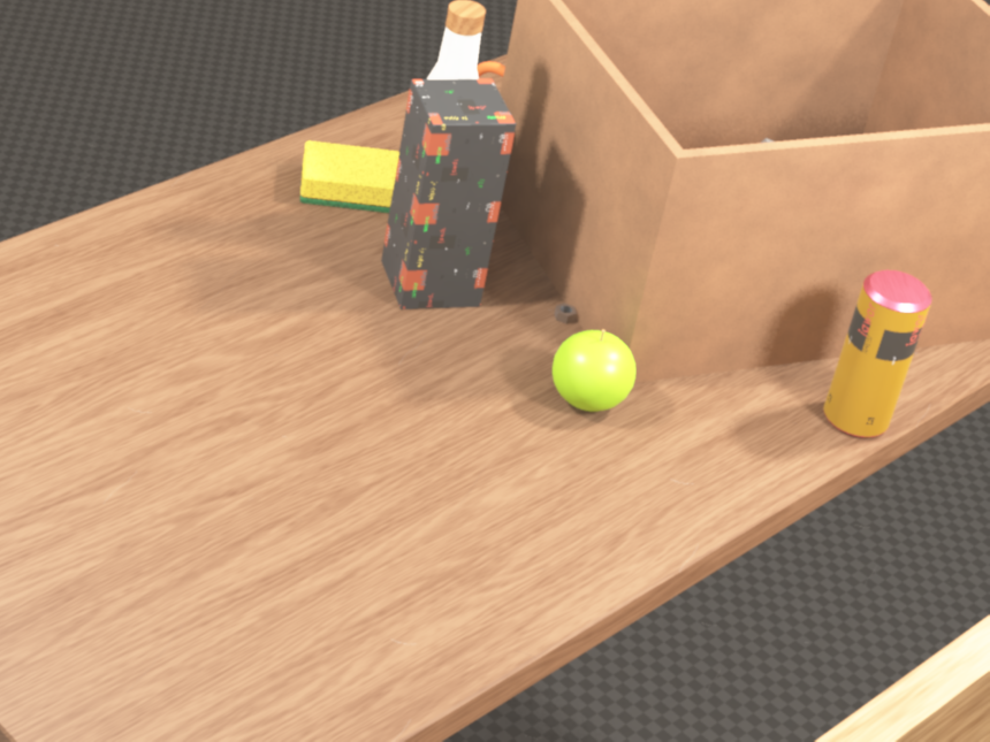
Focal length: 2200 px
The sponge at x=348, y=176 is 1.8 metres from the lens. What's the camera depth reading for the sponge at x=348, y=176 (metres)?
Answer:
1.8 metres.
